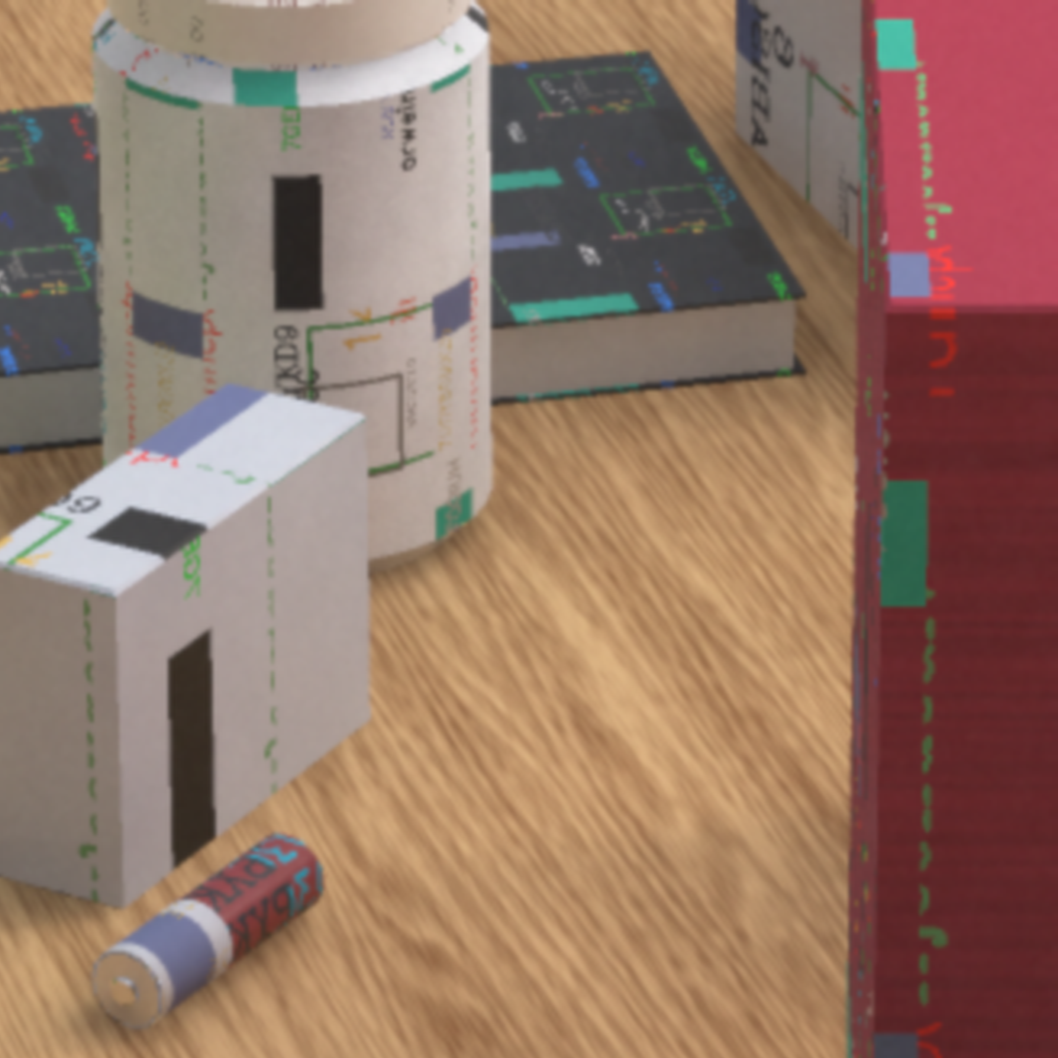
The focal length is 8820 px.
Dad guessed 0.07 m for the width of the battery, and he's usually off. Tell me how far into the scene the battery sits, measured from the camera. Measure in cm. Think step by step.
Real span ≈ 1.3 cm
Edges: (184, 898), (232, 963)
Span in the image = √((232 - 184)² + (963 - 898)²) = 81 px
Depth = focal length × real span / span in the image = 8820 × 1.3 / 81 = 141.6 cm
